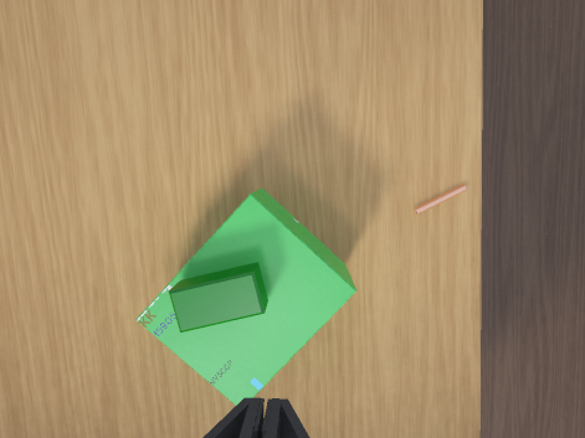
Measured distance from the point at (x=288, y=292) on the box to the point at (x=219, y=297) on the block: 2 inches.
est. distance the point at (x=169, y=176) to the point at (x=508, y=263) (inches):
37
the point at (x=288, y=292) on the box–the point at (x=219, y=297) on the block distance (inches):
2
